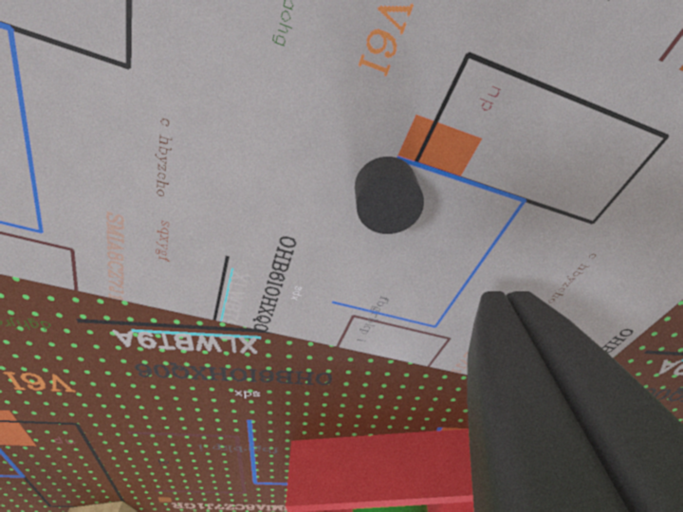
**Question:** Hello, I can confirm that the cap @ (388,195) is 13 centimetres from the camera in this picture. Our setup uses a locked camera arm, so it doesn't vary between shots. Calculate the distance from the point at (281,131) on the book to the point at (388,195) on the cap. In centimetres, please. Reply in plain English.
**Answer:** The straight-line distance between the point at (281,131) on the book and the point at (388,195) on the cap is 4 centimetres.

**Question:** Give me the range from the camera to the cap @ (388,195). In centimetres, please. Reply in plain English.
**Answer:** The distance between the lens and the cap @ (388,195) is 13 centimetres.

